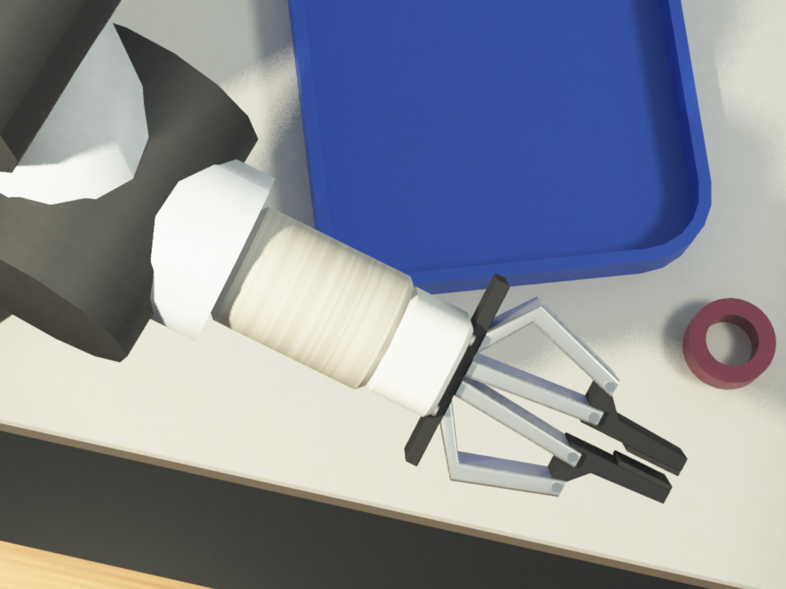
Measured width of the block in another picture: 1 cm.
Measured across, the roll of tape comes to 6 cm.
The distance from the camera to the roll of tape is 133 cm.
